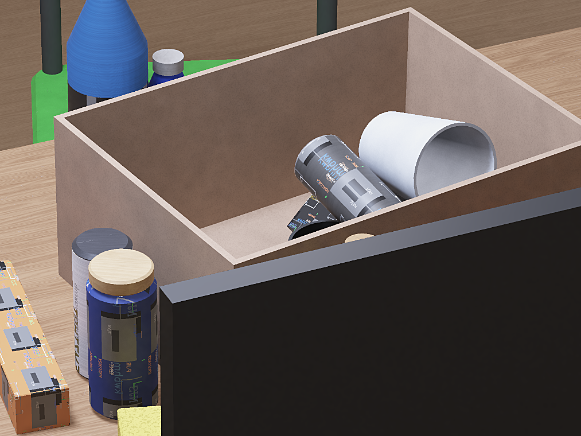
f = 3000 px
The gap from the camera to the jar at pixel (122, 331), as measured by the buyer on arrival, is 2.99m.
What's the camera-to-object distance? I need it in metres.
2.99
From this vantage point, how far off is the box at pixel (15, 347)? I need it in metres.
3.08
